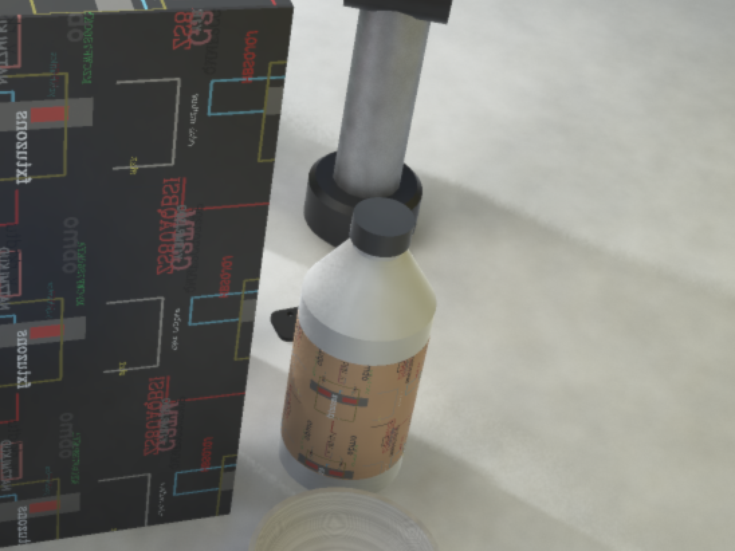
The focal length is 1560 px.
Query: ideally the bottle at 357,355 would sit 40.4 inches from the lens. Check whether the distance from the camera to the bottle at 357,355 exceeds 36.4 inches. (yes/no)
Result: no
